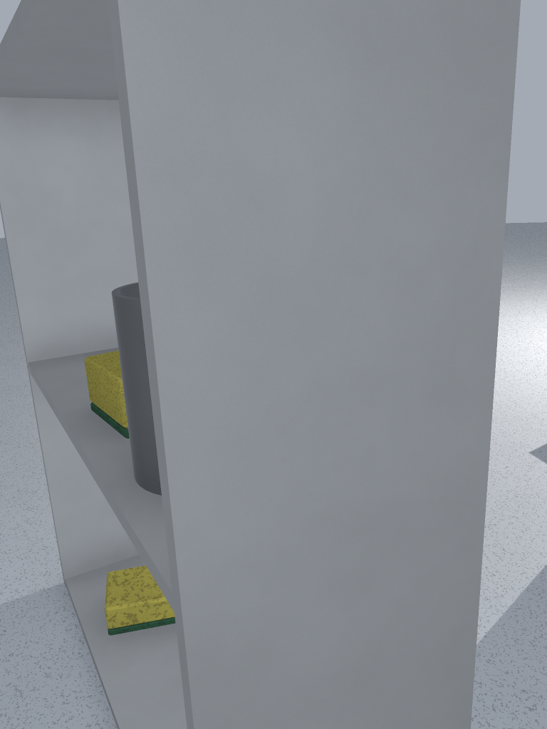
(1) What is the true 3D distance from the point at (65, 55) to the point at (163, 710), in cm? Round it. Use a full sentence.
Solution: In the real scene, the point at (65, 55) and the point at (163, 710) are separated by 46 cm, point to point.
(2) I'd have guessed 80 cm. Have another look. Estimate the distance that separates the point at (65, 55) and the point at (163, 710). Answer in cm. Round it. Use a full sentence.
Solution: From the point at (65, 55) to the point at (163, 710) it is 46 cm.
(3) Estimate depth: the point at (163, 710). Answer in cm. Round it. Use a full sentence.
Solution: Seen from the camera, the point at (163, 710) lies at a depth of 45 cm.
